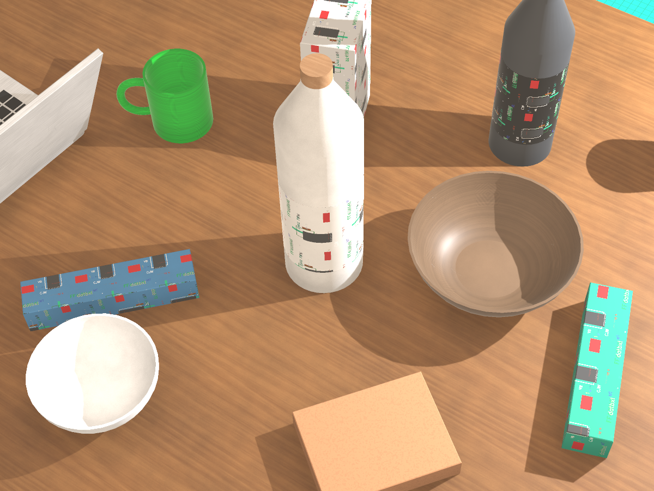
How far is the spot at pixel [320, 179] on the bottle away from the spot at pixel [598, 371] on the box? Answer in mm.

~344 mm

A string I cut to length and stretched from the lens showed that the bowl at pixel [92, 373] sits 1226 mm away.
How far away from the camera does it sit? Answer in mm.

1226 mm

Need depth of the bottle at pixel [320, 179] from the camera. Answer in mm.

~1122 mm

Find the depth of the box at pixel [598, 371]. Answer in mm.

~1177 mm

